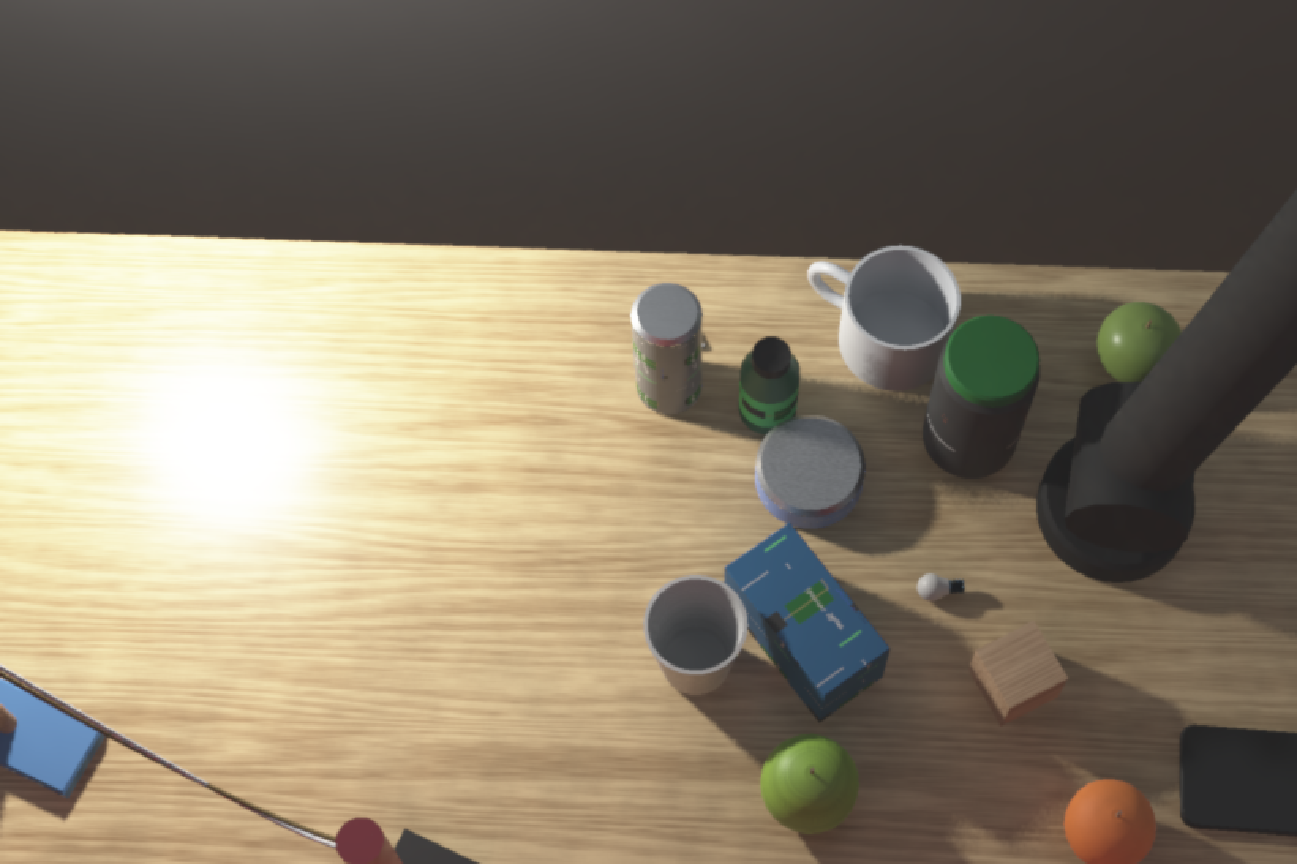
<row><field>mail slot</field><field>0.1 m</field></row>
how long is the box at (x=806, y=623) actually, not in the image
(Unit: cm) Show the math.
Distance ~ 155.7 cm
Opposite edges: (750, 550), (860, 692)
Apparent size = sqrt((860 - 750)**2 + (692 - 550)**2) = 180 px
Focal length ~ 2120 px
Actual size = distance * apparent size / focal length = 155.7 * 180 / 2120 = 13.2 cm
